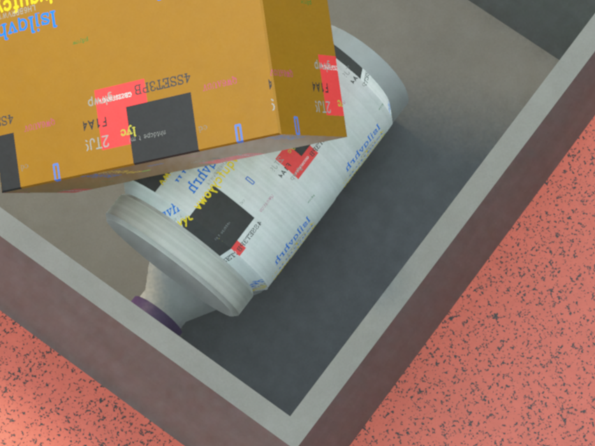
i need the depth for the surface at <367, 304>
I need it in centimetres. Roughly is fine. 107
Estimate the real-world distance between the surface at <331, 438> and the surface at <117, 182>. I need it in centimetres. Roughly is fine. 16
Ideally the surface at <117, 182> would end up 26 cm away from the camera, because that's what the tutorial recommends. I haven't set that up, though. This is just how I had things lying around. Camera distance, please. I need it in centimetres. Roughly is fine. 94
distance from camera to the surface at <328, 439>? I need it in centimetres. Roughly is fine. 95
